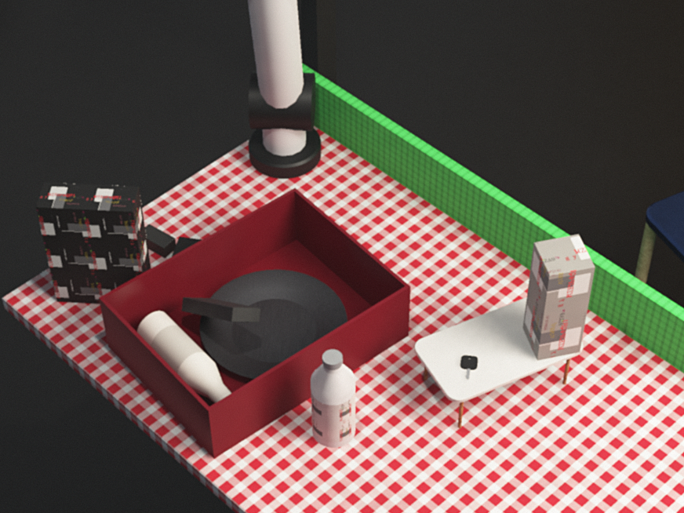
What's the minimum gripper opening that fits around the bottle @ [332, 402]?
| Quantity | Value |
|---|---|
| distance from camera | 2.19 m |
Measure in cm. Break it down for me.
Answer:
Depth = 219.0 cm, as given
Endpoints: (311, 398), (354, 398)
Size in the image = 354 − 311 = 43 px
Focal length ≈ 1490 px
Physical size = depth × size in the image ÷ focal length = 219.0 × 43 ÷ 1490 = 6.3 cm
